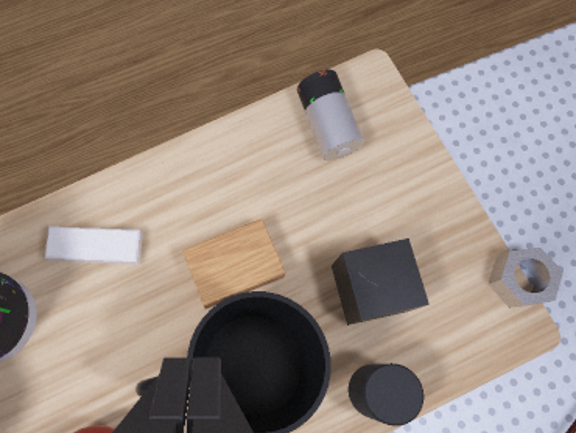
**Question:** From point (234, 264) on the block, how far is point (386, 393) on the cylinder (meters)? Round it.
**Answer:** approximately 0.13 m

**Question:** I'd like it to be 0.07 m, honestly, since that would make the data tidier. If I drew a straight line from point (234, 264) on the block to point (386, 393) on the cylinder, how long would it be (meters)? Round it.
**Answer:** approximately 0.13 m

